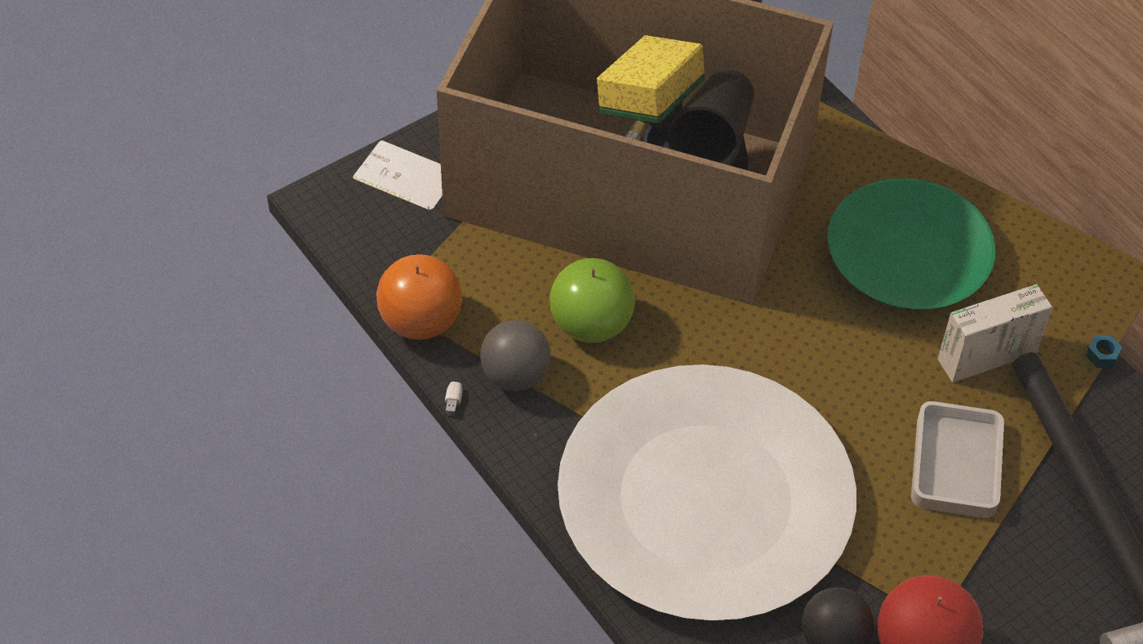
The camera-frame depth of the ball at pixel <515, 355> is 171cm.
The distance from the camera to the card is 190cm.
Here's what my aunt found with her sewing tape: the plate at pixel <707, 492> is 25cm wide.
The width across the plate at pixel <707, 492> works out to 25cm.
